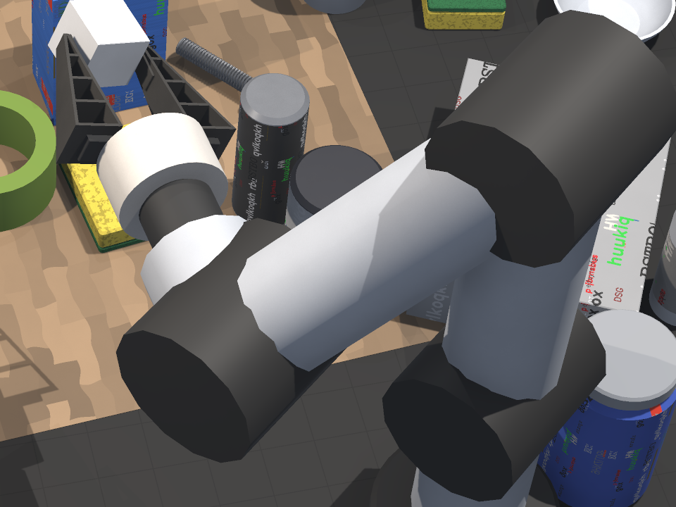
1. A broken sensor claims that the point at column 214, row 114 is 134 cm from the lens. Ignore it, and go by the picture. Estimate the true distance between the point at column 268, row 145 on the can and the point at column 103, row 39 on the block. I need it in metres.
Roughly 0.25 meters.
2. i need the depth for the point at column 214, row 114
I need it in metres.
Roughly 1.71 meters.
